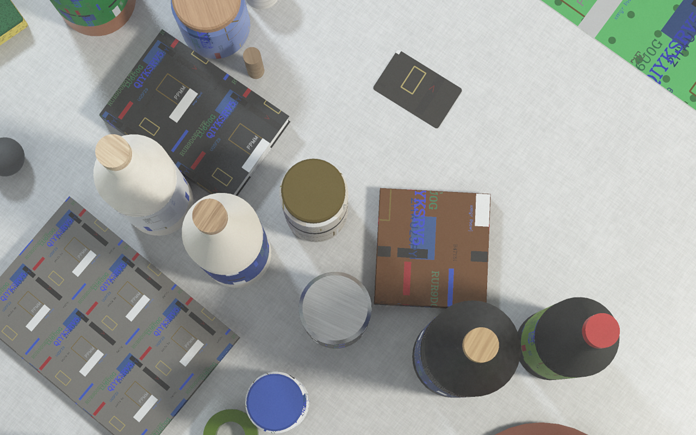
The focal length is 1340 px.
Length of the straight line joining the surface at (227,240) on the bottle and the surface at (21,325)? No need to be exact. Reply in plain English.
The 3D distance between the surface at (227,240) on the bottle and the surface at (21,325) comes to 0.3 meters.
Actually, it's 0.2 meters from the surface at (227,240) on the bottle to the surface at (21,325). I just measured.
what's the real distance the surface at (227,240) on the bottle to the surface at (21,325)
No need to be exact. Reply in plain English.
In the real scene, the surface at (227,240) on the bottle and the surface at (21,325) are separated by 0.2 meters, point to point.
